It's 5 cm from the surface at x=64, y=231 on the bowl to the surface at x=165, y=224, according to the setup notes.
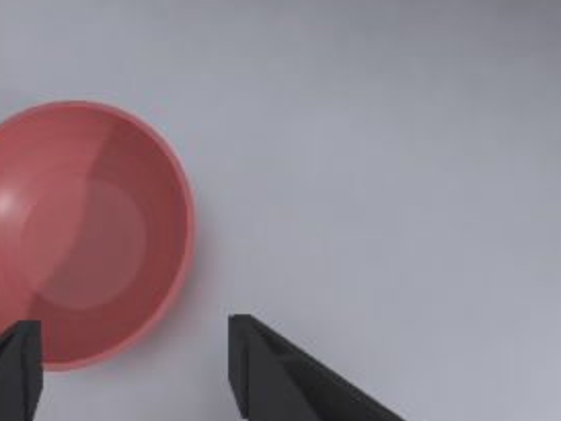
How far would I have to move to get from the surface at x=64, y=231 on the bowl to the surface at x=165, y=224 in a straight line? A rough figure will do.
5 cm.
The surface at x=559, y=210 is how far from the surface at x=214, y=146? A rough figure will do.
14 cm.
